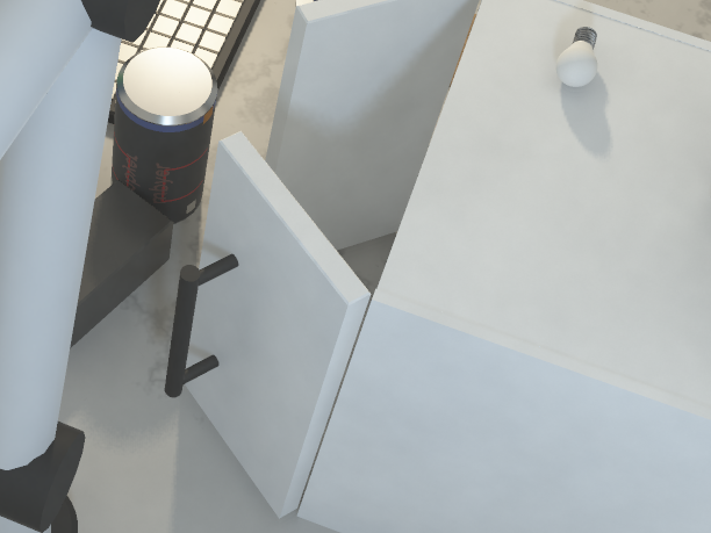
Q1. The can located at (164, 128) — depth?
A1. 93.9 cm

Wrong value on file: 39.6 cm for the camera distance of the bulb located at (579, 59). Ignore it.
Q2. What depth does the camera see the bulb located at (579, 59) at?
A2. 80 cm

